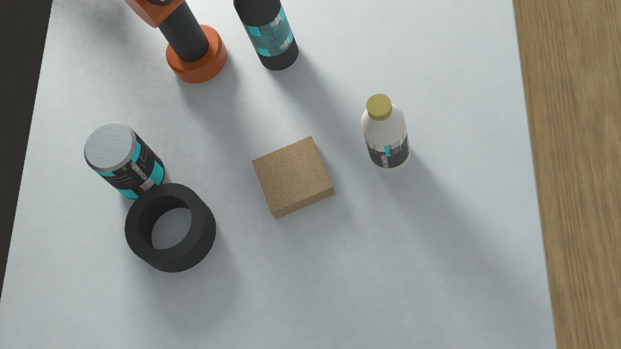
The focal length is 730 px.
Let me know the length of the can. approximately 111 mm
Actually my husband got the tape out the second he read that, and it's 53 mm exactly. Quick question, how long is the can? 53 mm
